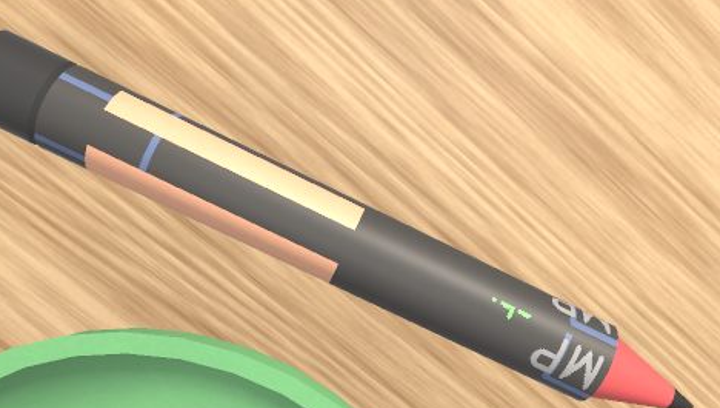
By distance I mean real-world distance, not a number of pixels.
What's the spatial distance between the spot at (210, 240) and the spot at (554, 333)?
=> 5.4 centimetres.
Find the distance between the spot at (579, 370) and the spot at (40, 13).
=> 9.1 centimetres.
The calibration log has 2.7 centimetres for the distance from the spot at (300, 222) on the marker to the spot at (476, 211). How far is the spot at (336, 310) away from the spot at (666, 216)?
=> 5.3 centimetres.
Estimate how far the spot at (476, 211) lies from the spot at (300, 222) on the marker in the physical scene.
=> 2.7 centimetres.
